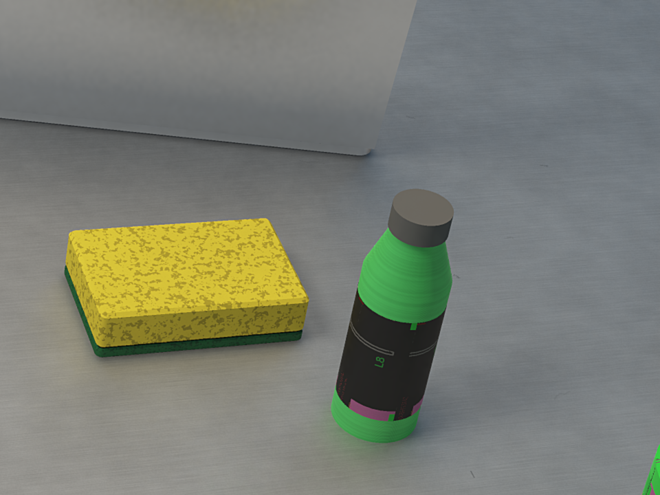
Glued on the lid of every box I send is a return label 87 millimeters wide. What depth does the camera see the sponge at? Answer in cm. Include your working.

Actual size ≈ 12.0 cm
Opposite edges: (72, 295), (297, 276)
Size in pixels = √((297 − 72)² + (295 − 276)²) = 226 px
Focal length ≈ 2220 px
Depth = focal length × actual size ÷ size in pixels = 2220 × 12.0 ÷ 226 = 117.9 cm
